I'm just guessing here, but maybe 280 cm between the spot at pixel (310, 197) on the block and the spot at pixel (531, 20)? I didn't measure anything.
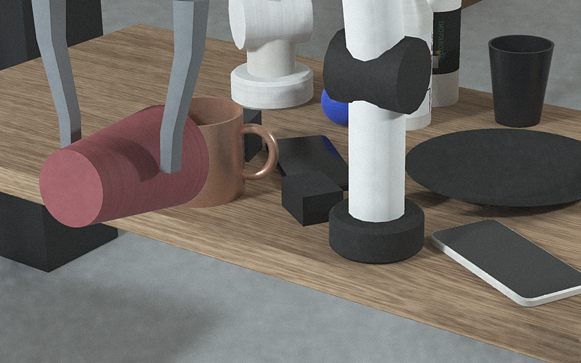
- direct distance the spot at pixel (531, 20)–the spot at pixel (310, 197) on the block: 351.2 cm.
